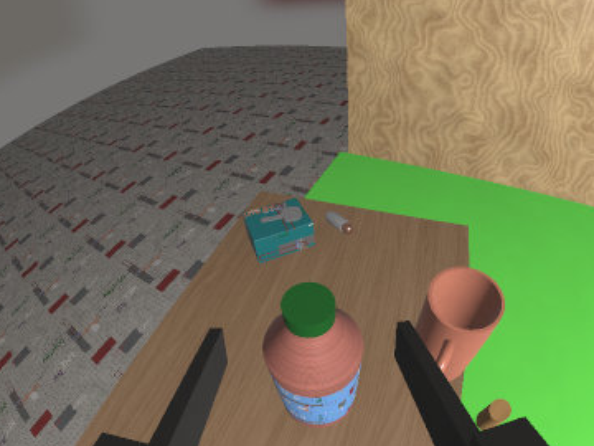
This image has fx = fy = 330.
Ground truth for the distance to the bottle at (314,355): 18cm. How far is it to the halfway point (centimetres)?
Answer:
9cm
